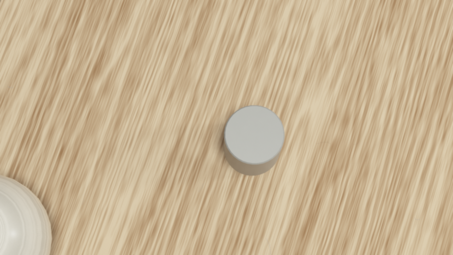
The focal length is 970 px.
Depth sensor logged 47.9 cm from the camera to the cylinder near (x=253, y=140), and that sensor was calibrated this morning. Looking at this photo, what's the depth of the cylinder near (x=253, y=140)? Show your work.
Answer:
Distance ≈ 47.9 cm, as given
There's nothing to calculate: the depth is 47.9 cm.
